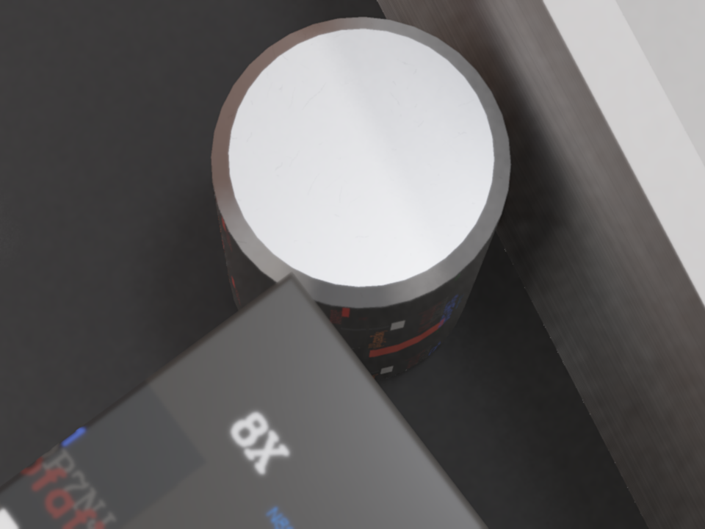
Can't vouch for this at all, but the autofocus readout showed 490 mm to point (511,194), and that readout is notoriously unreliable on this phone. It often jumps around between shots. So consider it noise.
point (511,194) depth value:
560 mm
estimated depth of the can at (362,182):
481 mm
